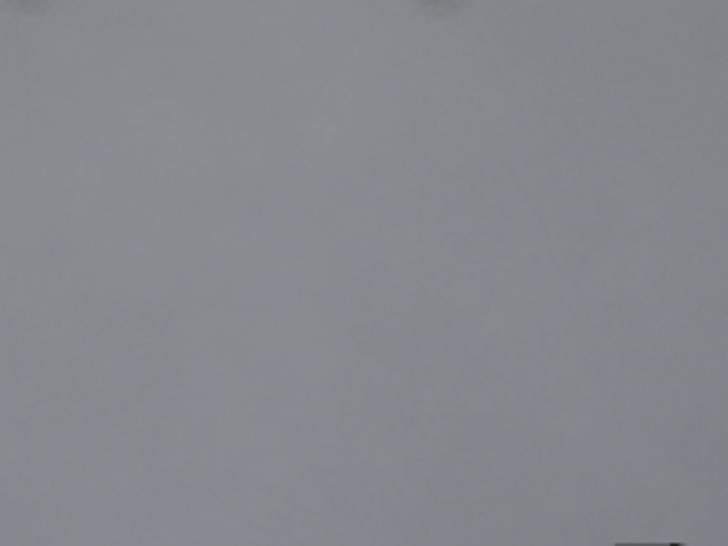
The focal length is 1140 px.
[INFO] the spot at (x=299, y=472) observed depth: 254 mm
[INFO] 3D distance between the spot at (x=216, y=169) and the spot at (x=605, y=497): 112 mm
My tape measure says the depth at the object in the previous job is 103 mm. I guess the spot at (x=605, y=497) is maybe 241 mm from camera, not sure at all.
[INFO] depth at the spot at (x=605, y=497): 259 mm
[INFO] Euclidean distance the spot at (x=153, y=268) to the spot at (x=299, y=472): 56 mm
